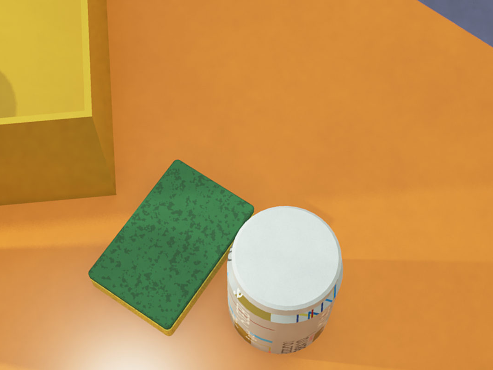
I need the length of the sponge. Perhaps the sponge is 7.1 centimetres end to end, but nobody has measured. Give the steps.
Depth ≈ 60.7 cm
Edges: (126, 308), (216, 182)
Span in the image = √((216 − 126)² + (308 − 182)²) = 155 px
Focal length ≈ 900 px
Real span = depth × span in the image ÷ focal length = 60.7 × 155 ÷ 900 = 10.5 cm
